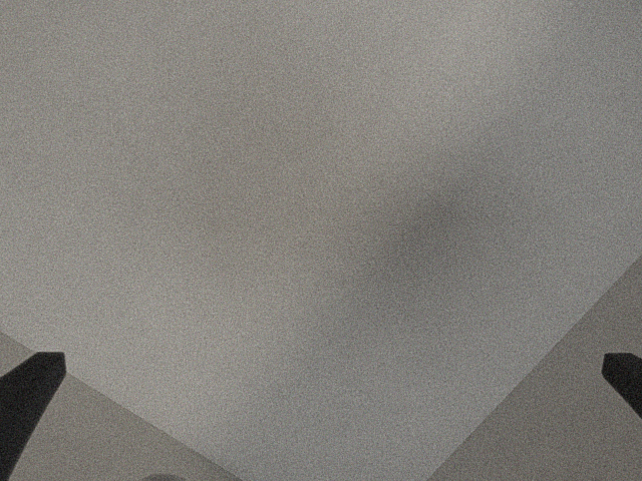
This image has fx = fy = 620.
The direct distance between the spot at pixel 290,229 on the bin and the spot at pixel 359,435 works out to 9.4 cm.
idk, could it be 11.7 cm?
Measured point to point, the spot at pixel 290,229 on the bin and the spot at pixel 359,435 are 9.4 cm apart.
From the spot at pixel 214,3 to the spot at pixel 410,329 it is 14.1 cm.
